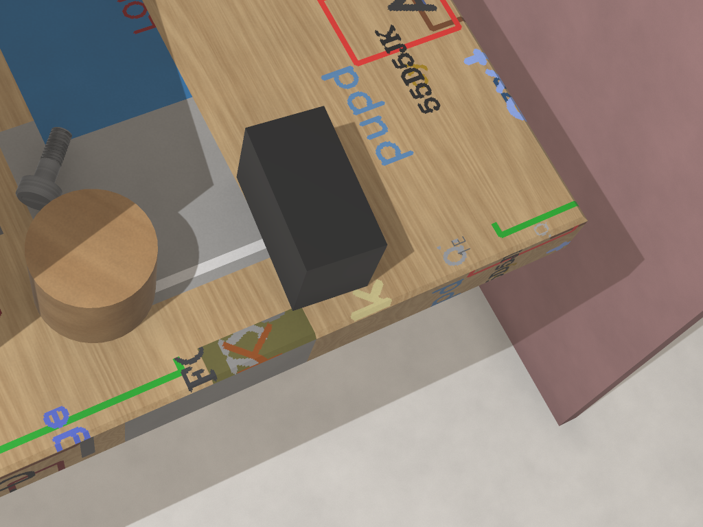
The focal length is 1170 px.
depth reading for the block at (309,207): 16 in.
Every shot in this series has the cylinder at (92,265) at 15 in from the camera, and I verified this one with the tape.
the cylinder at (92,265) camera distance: 15 in.
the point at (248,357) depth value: 16 in.
